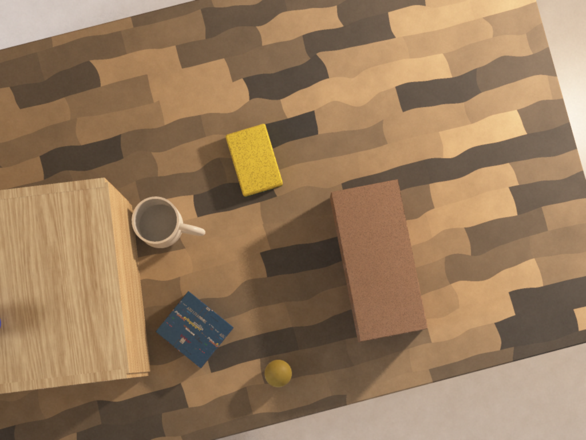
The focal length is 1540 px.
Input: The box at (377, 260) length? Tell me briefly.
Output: around 0.22 m
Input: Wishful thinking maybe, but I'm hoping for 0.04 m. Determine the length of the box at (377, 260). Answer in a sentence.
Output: I'd say 0.22 m.
